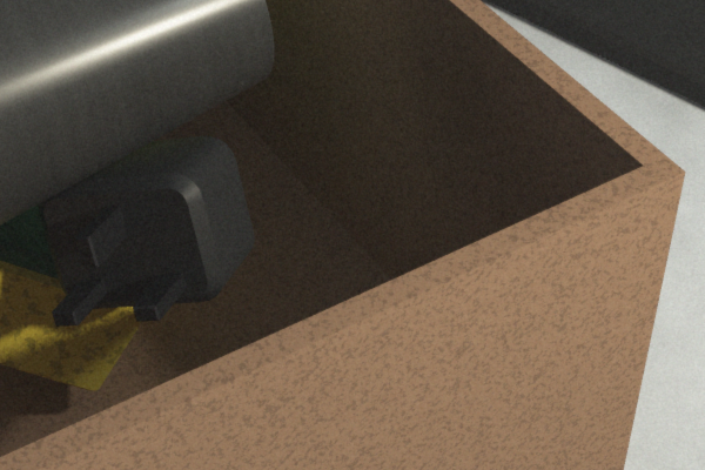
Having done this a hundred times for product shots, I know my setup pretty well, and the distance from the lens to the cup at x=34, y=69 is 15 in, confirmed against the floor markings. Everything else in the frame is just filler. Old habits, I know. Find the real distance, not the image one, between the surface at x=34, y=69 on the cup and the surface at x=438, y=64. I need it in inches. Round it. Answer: 5
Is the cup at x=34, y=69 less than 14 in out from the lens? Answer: No.
